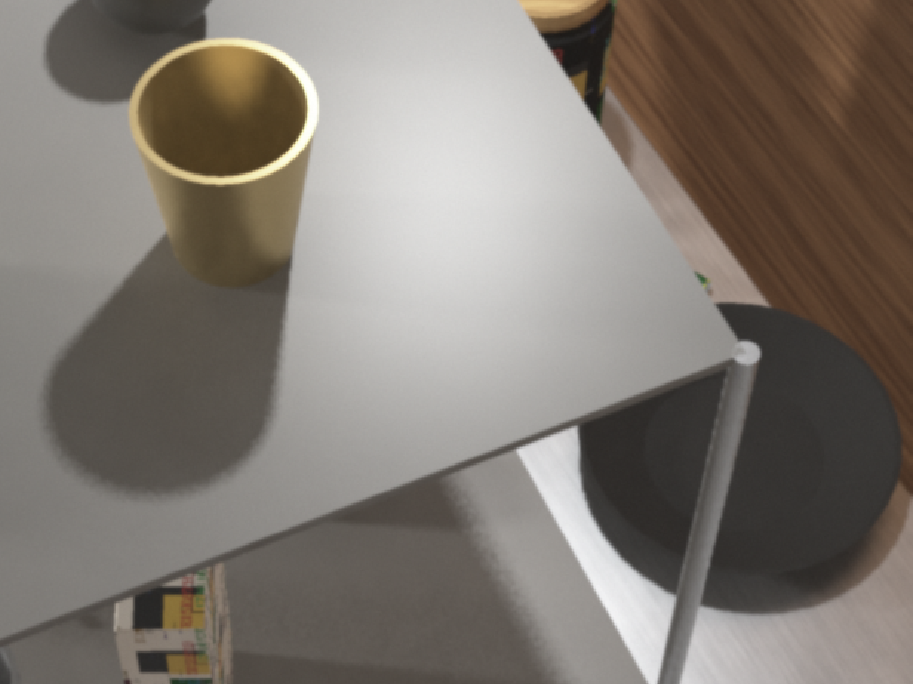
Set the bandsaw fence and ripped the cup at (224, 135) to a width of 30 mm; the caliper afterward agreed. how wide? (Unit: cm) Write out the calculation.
Physical size ≈ 3.0 cm (from the question)
No estimate is needed, so the answer is 3.0 cm.
